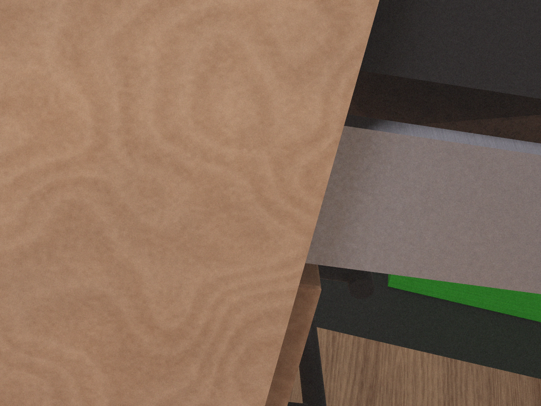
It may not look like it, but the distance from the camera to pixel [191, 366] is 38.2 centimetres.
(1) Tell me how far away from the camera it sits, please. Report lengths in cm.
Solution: 38.2 centimetres.
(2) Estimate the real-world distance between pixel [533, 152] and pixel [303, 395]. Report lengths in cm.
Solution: 15.1 centimetres.
